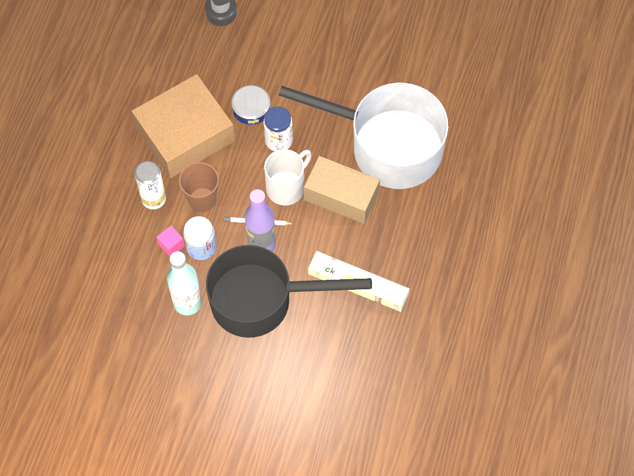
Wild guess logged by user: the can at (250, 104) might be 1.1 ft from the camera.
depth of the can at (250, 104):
10.5 ft
